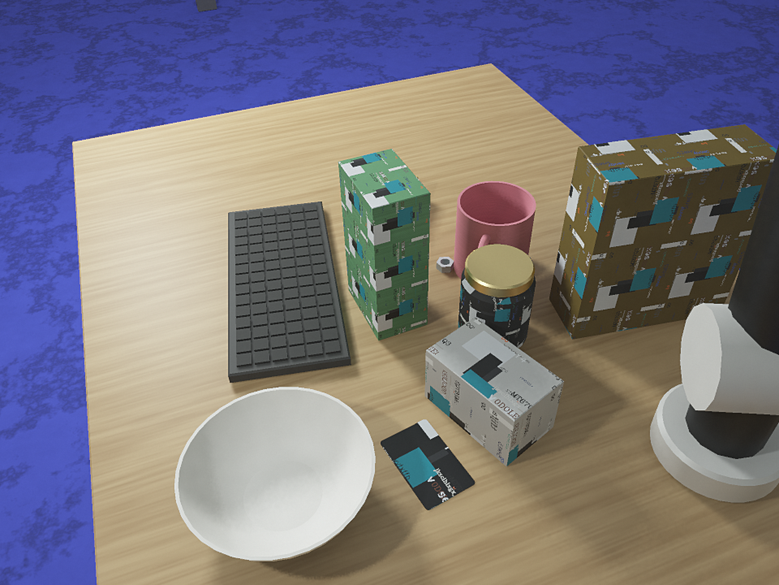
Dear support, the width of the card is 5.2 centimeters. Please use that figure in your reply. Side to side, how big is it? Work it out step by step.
Real size = 5.2 cm (from the question)
So the width is 5.2 cm.
